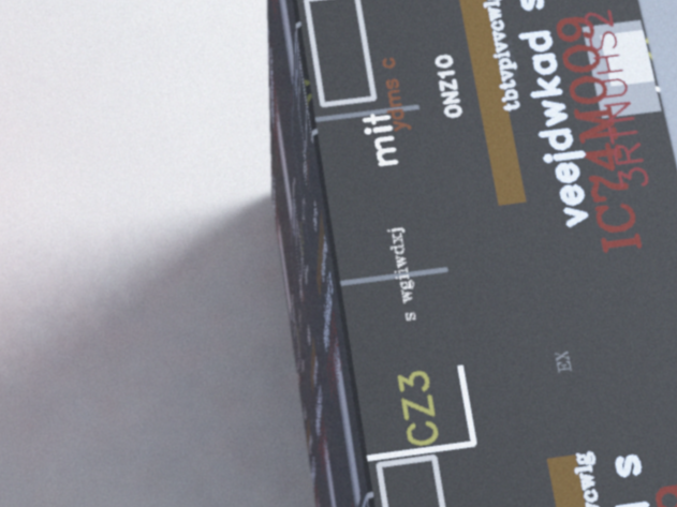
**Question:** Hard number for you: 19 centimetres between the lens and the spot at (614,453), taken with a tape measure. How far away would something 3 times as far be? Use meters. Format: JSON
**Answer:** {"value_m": 0.57}

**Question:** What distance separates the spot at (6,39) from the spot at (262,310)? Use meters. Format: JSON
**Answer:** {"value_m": 0.09}

